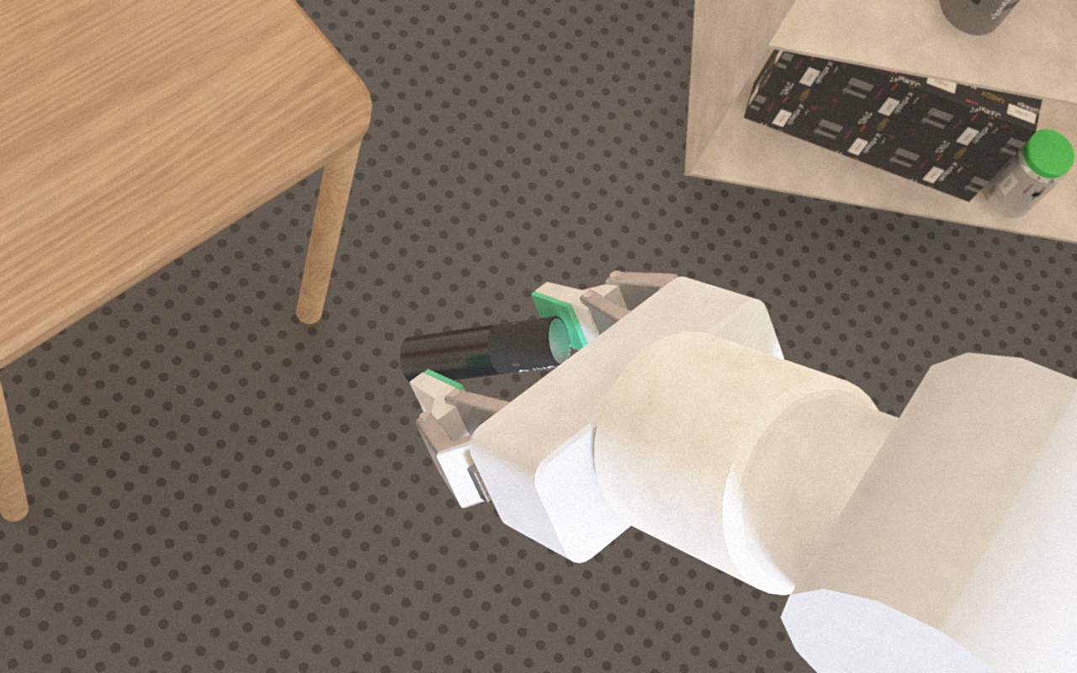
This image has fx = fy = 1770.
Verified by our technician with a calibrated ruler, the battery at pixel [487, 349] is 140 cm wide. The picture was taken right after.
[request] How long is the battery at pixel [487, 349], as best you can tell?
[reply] 7.3 cm
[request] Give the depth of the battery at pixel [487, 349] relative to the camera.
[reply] 72.6 cm
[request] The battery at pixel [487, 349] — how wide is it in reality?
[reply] That 140 cm doesn't fit this picture. I'd estimate 2 cm.
